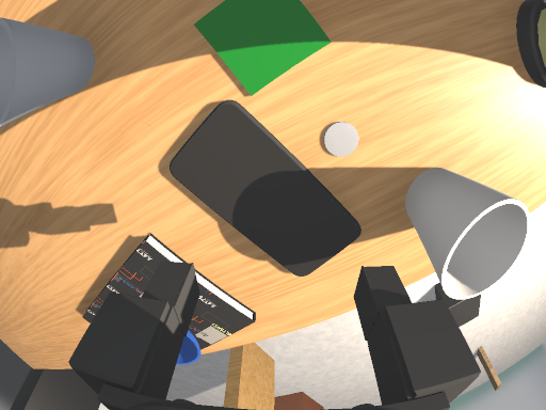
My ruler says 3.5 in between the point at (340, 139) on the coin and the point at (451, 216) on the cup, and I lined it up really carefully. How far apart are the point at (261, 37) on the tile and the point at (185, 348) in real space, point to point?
approximately 12 in
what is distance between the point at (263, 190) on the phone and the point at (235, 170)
approximately 1 in
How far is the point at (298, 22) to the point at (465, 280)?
approximately 8.2 in
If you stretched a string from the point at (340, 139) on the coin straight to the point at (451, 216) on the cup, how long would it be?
3.5 in
